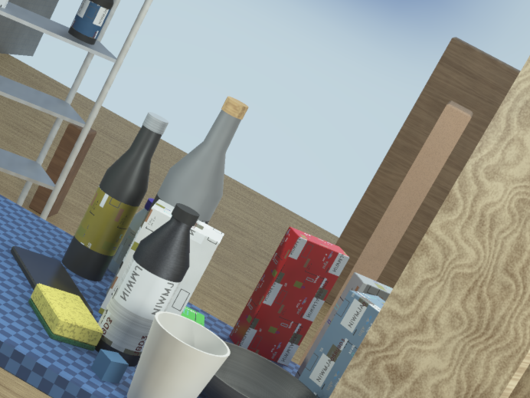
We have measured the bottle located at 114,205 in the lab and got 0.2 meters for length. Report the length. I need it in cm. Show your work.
Physical size = 20.0 cm (given)
Answer: 20.0 cm
